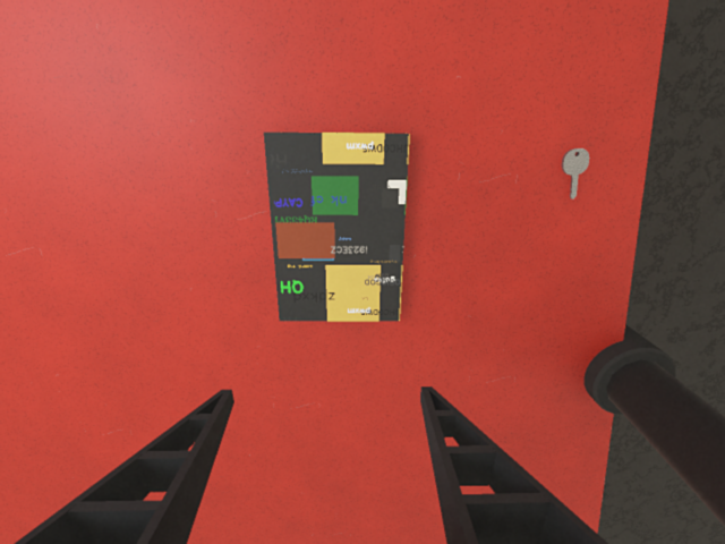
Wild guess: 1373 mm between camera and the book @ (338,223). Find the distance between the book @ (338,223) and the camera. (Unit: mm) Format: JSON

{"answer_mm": 331}

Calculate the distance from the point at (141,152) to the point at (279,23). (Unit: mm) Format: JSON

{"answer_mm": 161}

